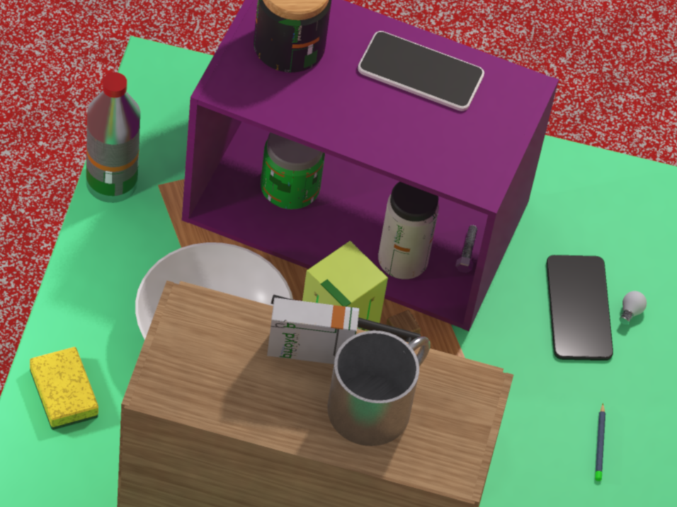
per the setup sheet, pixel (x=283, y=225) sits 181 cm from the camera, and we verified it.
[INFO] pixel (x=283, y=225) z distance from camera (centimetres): 181
